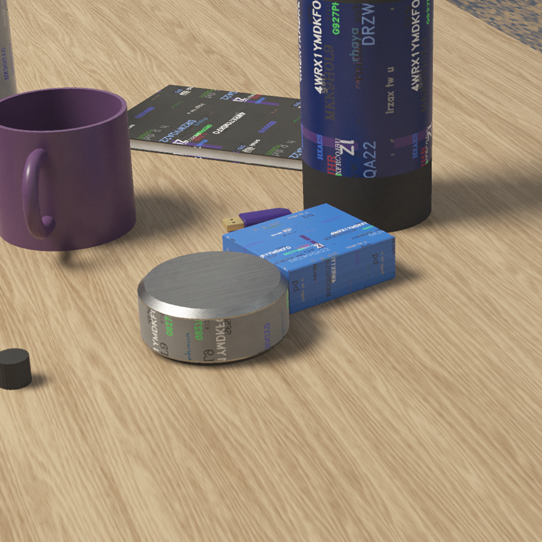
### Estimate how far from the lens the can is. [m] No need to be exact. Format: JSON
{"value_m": 0.81}

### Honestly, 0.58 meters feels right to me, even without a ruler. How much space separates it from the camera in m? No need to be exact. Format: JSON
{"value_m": 0.81}

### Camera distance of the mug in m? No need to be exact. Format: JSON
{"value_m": 0.94}

